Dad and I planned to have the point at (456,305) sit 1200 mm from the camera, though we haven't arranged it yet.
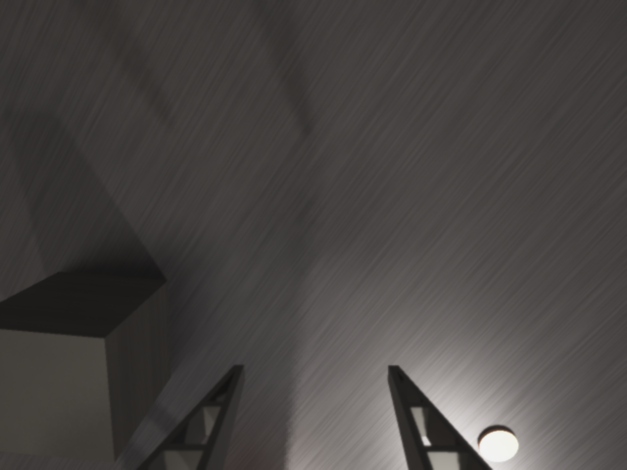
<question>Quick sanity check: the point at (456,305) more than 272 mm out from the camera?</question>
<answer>no</answer>
